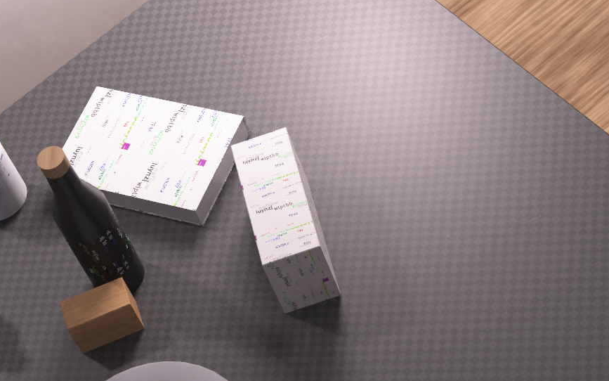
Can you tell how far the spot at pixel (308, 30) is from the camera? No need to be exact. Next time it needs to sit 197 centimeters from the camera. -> About 246 centimeters from the camera.
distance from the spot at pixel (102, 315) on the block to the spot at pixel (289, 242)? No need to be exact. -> Around 23 centimeters.
